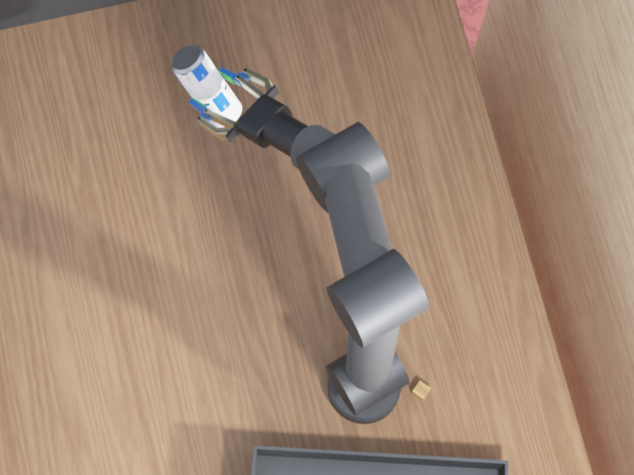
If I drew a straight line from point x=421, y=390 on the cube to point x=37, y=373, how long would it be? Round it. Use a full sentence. The segment joining point x=421, y=390 on the cube and point x=37, y=373 has a length of 2 feet.
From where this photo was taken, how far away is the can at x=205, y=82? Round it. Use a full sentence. The scene depth at the can at x=205, y=82 is 7 feet.
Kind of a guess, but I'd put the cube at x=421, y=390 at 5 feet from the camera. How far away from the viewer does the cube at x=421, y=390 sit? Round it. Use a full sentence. The distance between the lens and the cube at x=421, y=390 is 8 feet.
